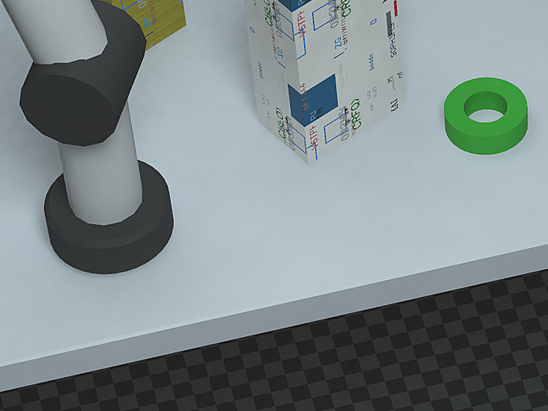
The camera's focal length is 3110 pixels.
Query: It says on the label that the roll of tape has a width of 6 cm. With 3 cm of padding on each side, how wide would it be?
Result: 12 cm
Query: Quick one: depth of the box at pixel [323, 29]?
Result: 220 cm
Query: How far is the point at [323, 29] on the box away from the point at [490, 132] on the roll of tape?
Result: 15 cm
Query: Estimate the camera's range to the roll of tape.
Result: 227 cm
